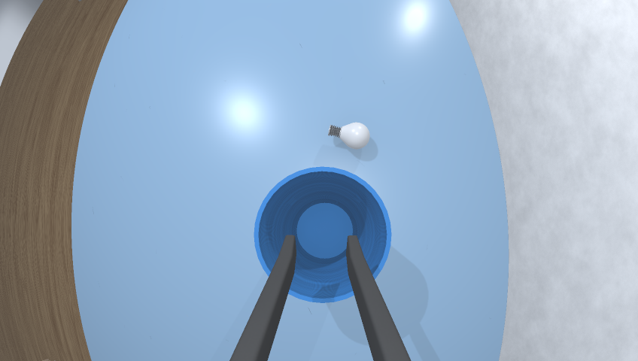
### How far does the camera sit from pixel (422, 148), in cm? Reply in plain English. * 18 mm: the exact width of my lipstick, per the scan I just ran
Depth: 25.7 cm.

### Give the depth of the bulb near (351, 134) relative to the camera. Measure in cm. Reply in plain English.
It's roughly 23.7 cm from the lens.

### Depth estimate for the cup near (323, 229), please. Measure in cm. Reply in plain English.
Depth: 24.4 cm.

